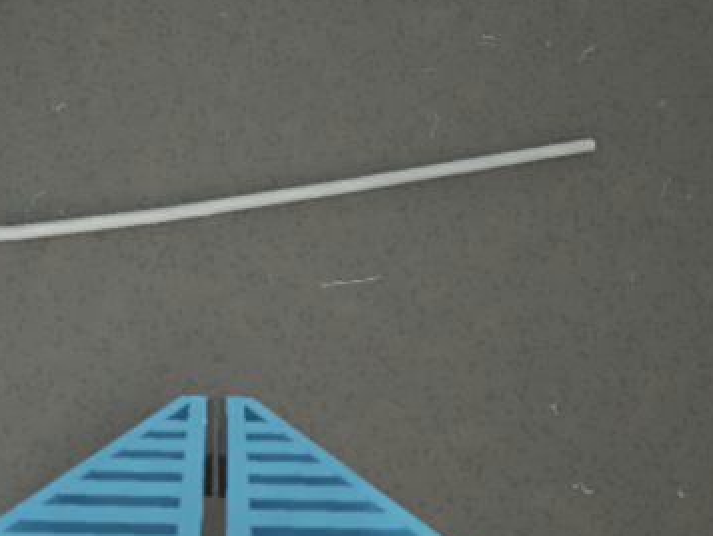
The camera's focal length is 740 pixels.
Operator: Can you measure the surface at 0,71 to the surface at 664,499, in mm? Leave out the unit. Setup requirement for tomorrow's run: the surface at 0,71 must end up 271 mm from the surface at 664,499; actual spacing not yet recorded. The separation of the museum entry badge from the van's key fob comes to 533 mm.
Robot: 236
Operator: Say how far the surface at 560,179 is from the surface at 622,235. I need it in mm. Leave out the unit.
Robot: 26
